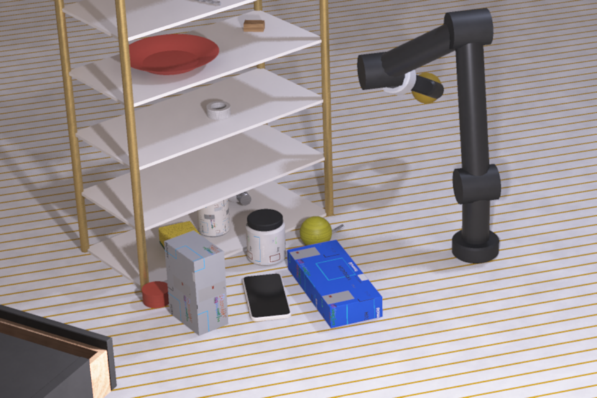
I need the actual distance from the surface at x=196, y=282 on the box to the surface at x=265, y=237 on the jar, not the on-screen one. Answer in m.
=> 0.28
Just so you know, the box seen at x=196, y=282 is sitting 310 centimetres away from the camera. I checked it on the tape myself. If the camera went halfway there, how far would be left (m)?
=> 1.55
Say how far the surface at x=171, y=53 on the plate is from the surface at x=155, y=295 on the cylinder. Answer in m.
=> 0.48
